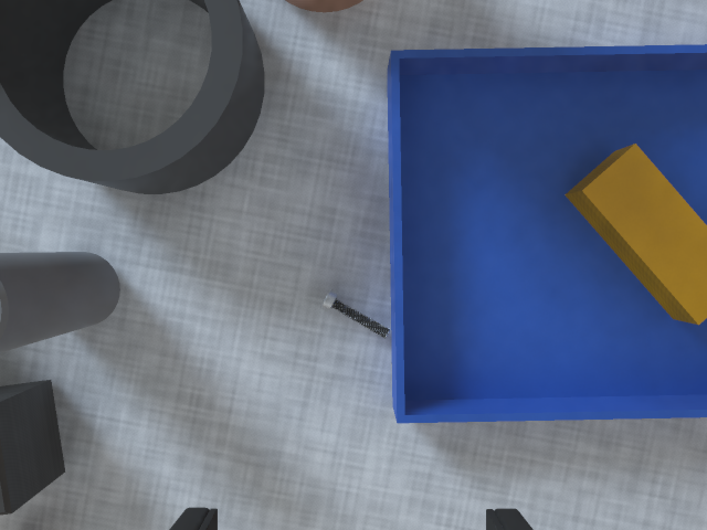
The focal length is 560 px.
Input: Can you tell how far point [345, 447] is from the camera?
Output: 24.4 cm
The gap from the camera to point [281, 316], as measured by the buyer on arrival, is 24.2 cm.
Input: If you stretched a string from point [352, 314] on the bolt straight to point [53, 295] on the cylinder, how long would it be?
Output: 11.2 cm
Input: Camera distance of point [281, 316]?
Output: 24.2 cm
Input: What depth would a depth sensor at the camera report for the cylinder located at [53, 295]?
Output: 18.7 cm
